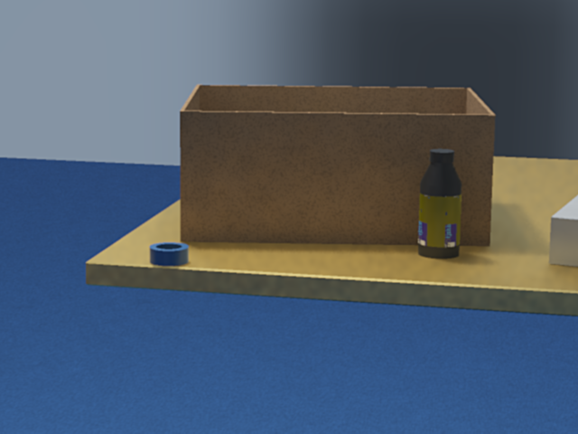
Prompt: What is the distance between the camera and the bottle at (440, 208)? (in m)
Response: It's about 1.85 meters away.

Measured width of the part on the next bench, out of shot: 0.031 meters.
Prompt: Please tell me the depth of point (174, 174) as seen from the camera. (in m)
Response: 6.52 meters.

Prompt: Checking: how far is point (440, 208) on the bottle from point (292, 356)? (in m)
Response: About 2.05 meters.

